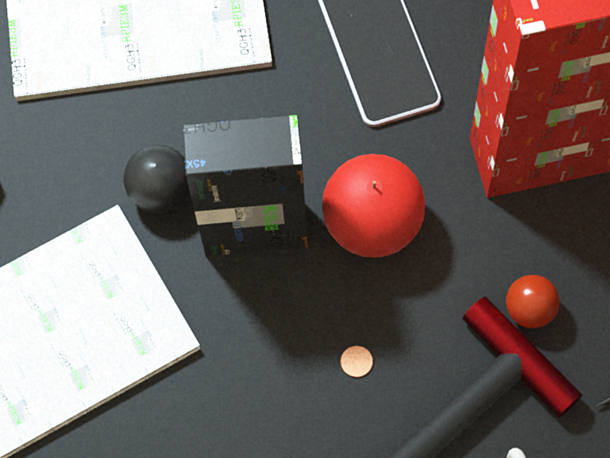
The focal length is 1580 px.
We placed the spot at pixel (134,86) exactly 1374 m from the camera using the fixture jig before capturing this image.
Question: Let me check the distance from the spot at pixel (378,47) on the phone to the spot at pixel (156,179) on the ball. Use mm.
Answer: Somewhere around 237 mm.

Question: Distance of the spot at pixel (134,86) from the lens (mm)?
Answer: It looks closer to 1374 mm, so I'd double-check that 1374 m.

